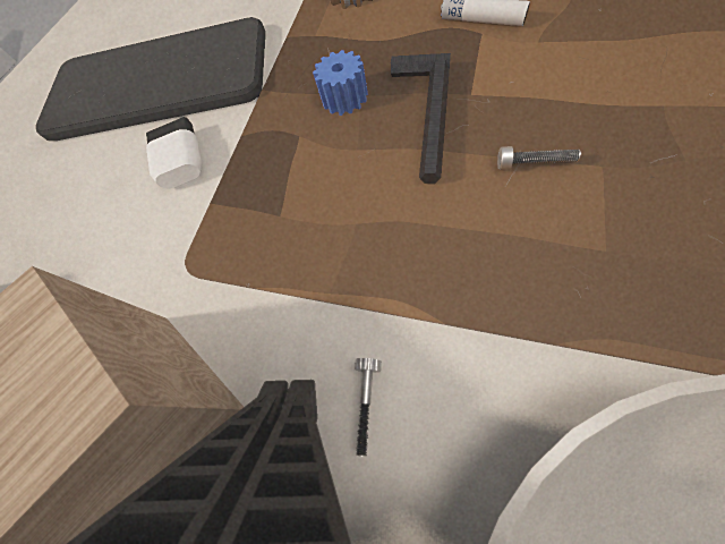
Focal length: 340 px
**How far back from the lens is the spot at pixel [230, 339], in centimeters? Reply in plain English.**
The distance from the camera to the spot at pixel [230, 339] is 14 cm.

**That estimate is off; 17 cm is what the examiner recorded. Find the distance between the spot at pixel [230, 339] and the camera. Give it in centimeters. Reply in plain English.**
In camera coordinates, the spot at pixel [230, 339] has a depth of 17 cm.

